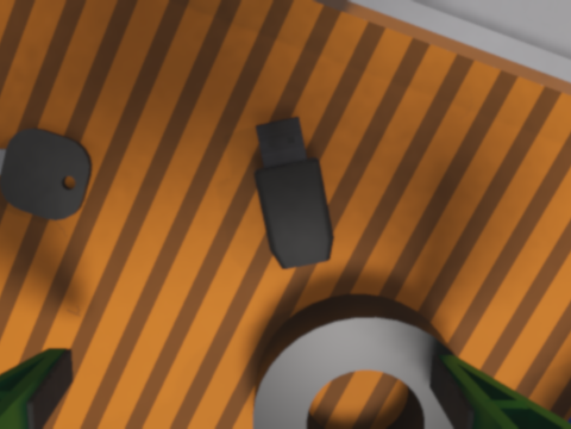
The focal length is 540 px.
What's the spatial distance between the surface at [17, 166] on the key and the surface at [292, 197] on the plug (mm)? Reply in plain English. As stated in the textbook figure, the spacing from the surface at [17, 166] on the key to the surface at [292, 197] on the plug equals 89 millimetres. Straight line: 89 millimetres.
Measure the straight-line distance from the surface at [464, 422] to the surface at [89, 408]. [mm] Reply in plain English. I get 127 millimetres.
